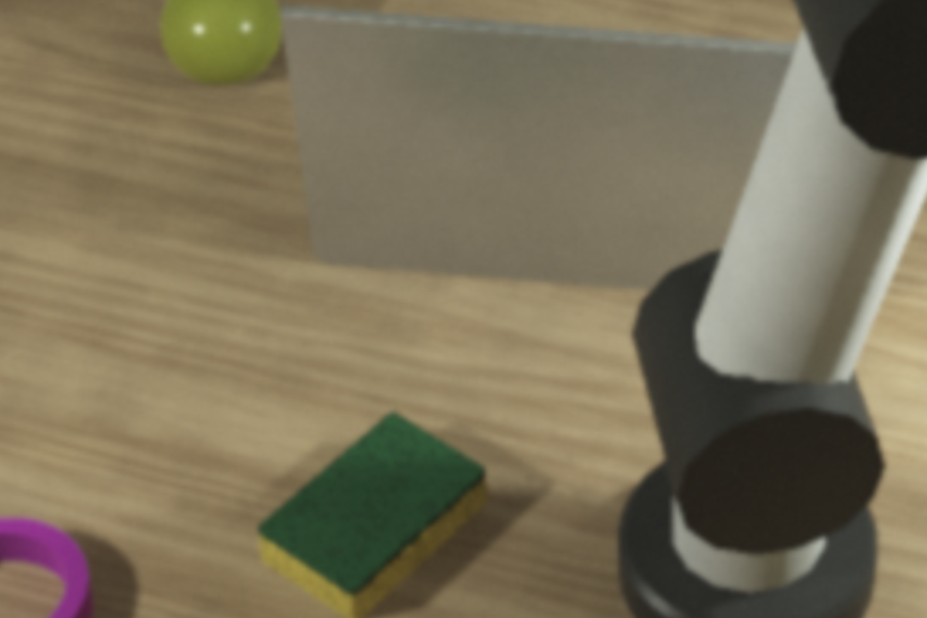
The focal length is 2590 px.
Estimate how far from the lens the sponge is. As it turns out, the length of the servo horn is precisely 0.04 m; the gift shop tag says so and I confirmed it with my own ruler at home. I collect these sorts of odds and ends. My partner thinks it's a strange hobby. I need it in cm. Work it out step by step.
Actual size ≈ 11.4 cm
Edges: (298, 582), (445, 446)
Size in the image = √((445 − 298)² + (582 − 446)²) = 200 px
Depth = focal length × actual size ÷ size in the image = 2590 × 11.4 ÷ 200 = 147.6 cm
